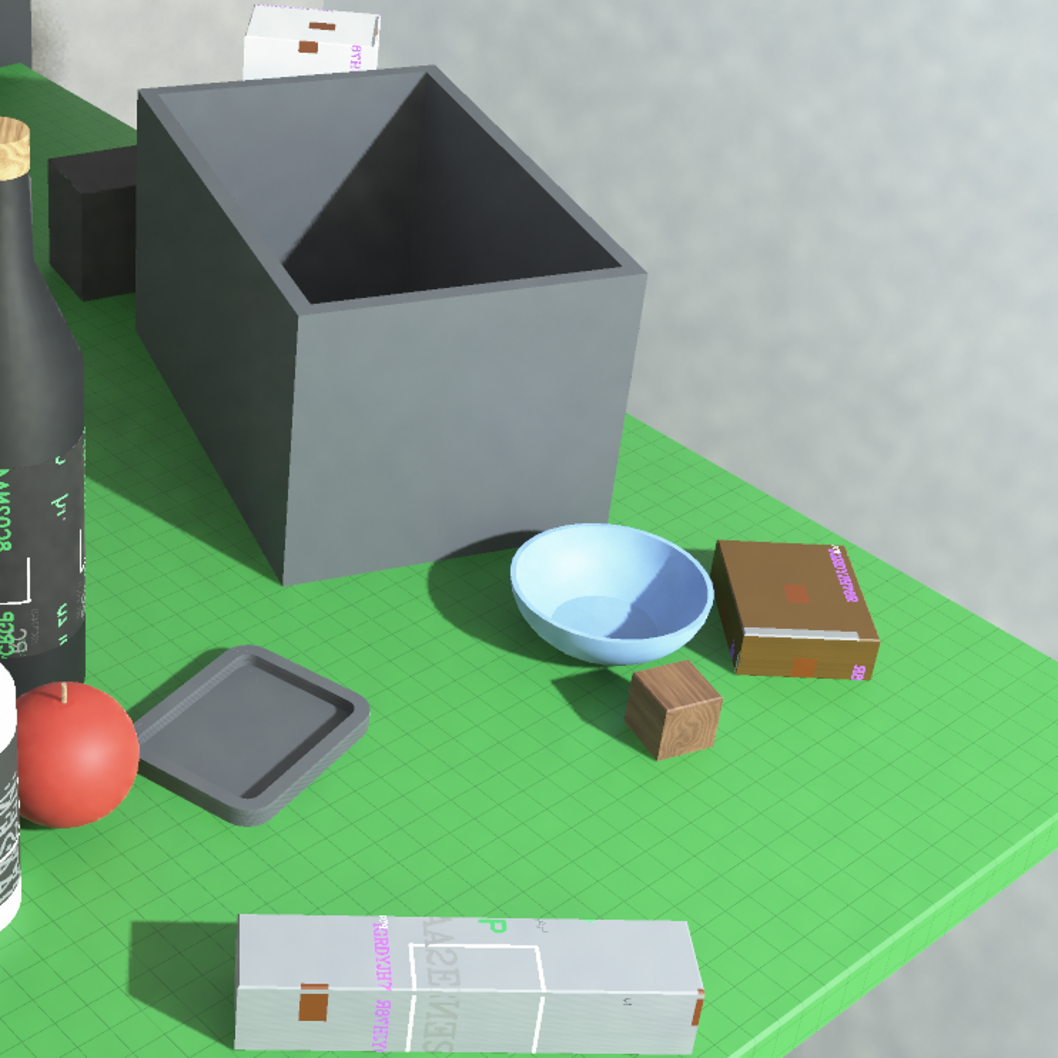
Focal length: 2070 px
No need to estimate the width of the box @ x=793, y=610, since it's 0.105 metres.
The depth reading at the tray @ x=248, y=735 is 1.357 metres.
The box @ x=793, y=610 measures 0.105 metres across.
